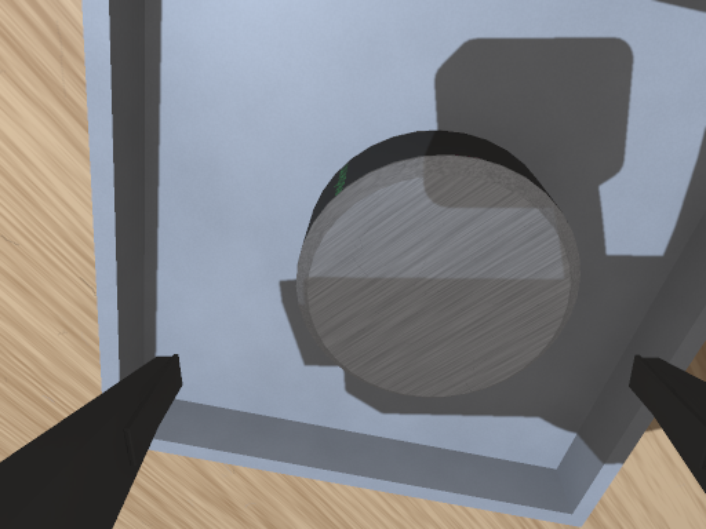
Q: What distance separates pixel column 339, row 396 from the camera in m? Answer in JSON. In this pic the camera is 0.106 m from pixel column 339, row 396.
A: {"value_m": 0.106}
